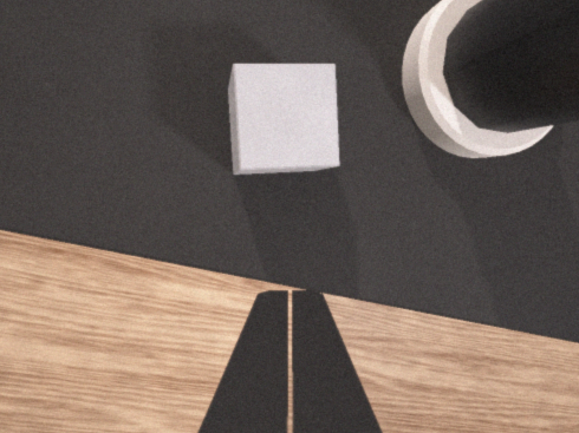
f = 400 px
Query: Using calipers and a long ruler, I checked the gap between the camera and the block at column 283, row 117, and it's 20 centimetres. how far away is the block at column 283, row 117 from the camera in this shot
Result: It's 20 centimetres away.
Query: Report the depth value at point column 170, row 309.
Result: 124.7 centimetres from the camera.
